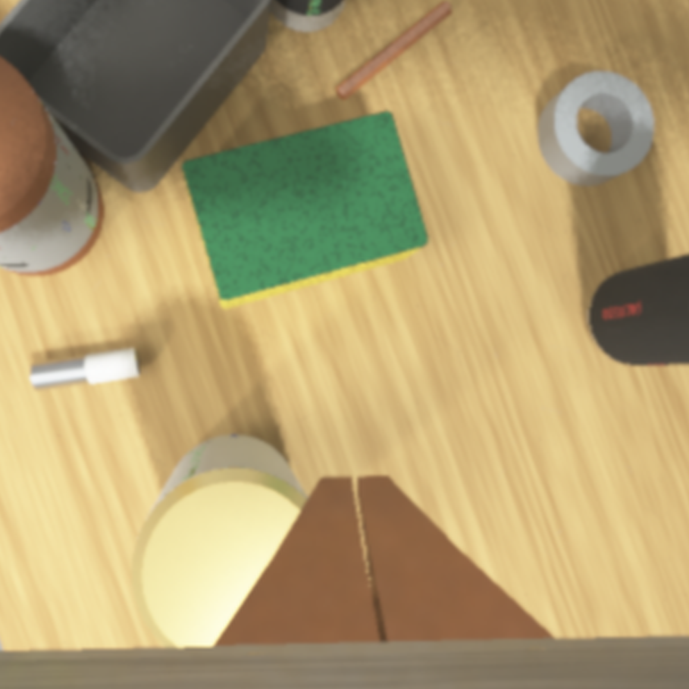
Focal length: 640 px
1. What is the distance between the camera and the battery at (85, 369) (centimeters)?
30.3 cm
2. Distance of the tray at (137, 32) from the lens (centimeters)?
32.5 cm
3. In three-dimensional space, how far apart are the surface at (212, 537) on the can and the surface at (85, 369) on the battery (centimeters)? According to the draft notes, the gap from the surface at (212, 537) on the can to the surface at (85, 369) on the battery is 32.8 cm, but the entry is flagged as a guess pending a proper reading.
13.7 cm
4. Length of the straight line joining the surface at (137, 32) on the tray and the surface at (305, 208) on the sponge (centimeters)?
13.4 cm
